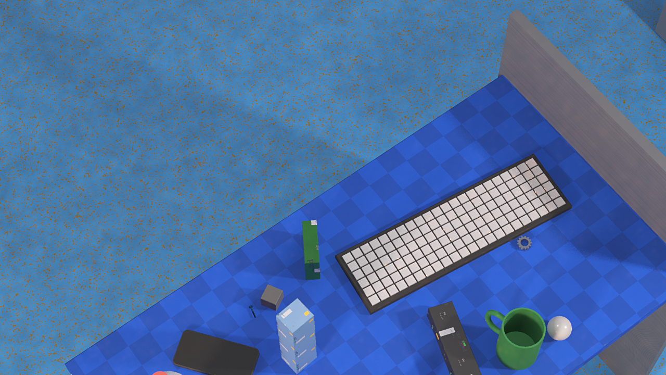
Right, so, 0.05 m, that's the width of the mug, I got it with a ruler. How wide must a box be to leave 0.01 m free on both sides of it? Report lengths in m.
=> It works out to 0.07 m.
